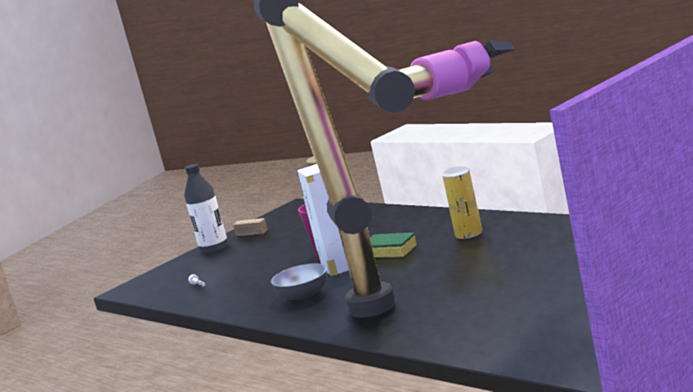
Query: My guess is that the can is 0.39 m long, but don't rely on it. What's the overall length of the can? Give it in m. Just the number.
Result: 0.14
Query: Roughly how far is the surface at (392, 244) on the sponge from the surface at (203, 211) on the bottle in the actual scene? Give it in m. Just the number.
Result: 0.5
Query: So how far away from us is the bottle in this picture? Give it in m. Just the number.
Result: 2.45
